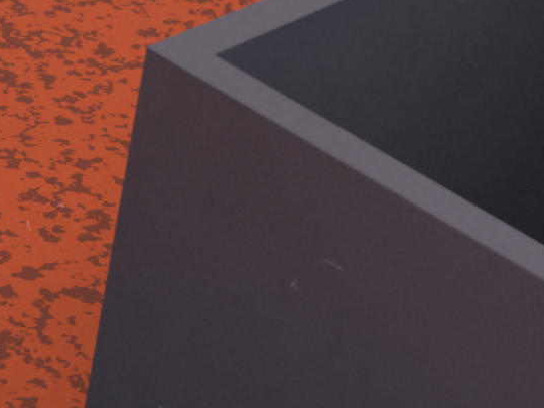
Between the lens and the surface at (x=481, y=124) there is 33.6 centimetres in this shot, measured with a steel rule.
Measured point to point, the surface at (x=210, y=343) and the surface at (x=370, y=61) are 5.3 centimetres apart.
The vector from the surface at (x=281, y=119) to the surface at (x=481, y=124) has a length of 9.7 centimetres.
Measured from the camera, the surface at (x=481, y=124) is 33.6 centimetres away.
